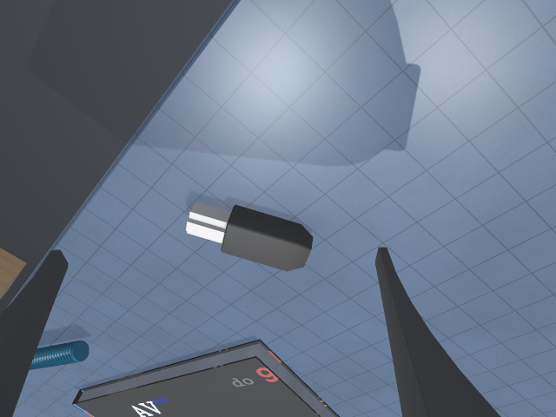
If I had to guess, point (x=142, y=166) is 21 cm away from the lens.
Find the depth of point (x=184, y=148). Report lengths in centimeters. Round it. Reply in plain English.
Point (x=184, y=148) has a depth from the camera of 15 cm.

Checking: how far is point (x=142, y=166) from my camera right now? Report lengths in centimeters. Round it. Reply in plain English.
Point (x=142, y=166) has a depth from the camera of 16 cm.

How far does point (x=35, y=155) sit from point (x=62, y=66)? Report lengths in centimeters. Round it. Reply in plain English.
Taking depth into account, point (x=62, y=66) and point (x=35, y=155) are 35 cm apart.

